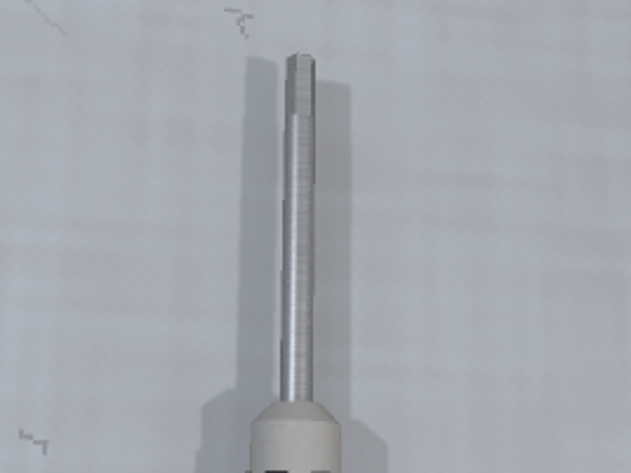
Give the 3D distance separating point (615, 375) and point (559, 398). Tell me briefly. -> About 1.1 cm, straight-line.
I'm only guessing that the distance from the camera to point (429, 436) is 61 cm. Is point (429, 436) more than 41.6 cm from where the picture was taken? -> no
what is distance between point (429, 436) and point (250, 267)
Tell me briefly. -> Close to 3.8 cm.
